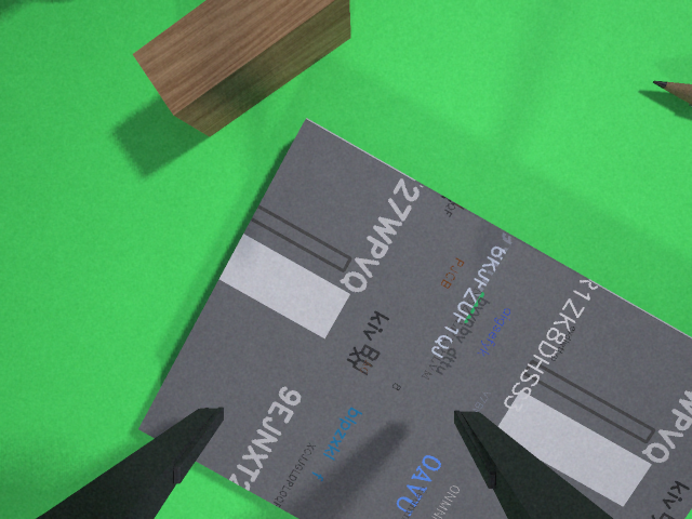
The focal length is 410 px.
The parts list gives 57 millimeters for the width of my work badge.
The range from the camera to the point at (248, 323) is 176 millimeters.
